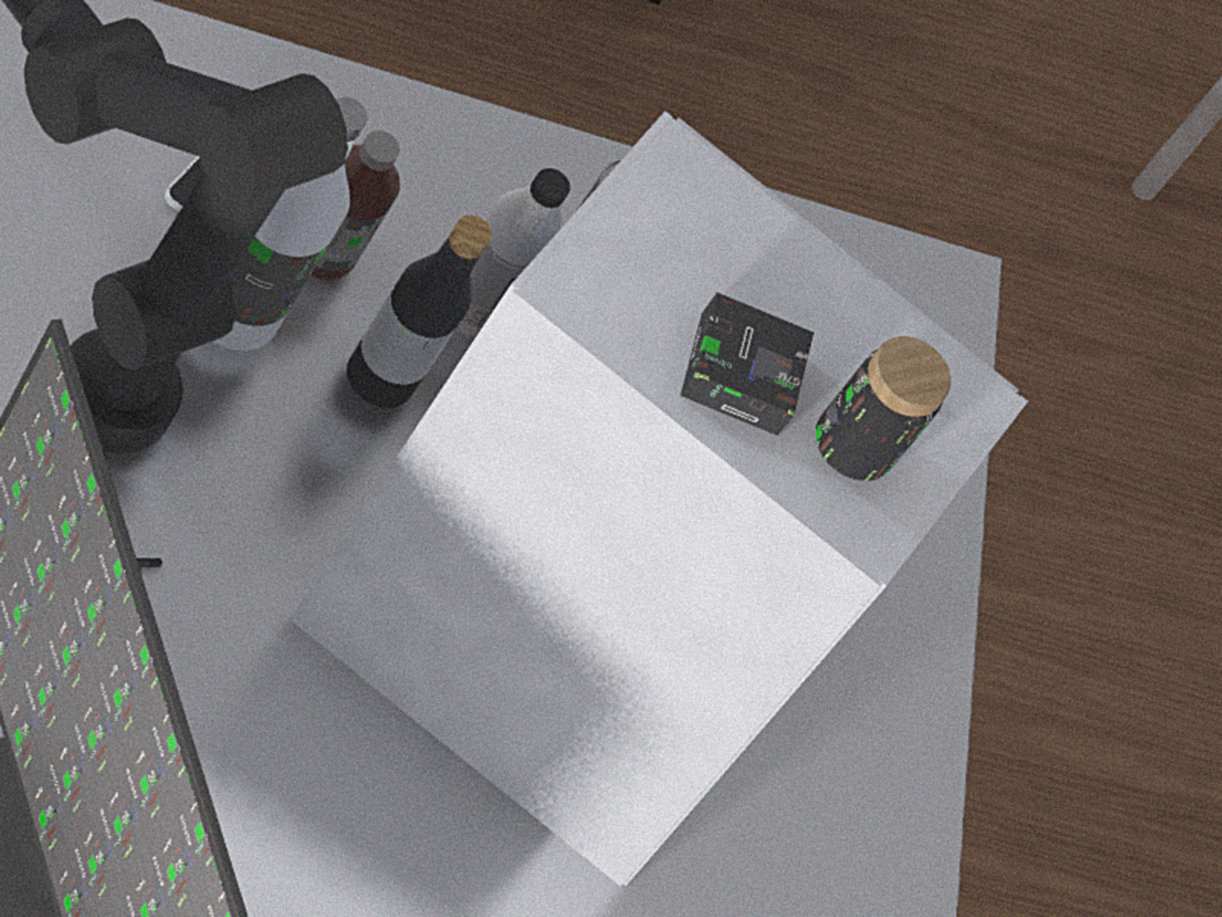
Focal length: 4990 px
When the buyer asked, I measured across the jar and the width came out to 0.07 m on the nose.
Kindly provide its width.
Using the given value, 0.07 m.
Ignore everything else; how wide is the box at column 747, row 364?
0.09 m wide.
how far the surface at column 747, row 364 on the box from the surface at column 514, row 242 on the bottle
0.62 m
